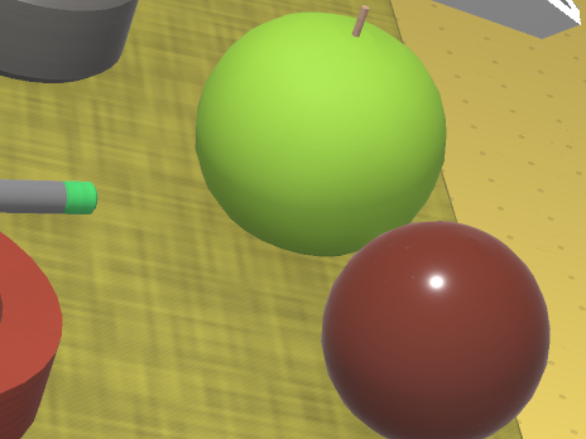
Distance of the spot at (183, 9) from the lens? 105.9 centimetres
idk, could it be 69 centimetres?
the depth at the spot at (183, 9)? 105.9 centimetres
